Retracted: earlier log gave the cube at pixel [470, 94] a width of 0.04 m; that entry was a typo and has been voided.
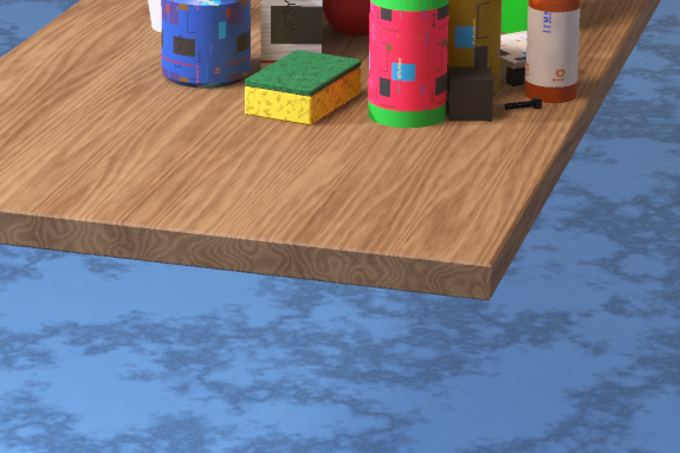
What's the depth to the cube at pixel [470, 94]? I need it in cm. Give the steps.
True span ≈ 3.9 cm
Opposite edges: (447, 94), (492, 94)
Span in the image = 492 - 447 = 45 px
Focal length ≈ 2530 px
Depth = focal length × true span / span in the image = 2530 × 3.9 / 45 = 219.3 cm
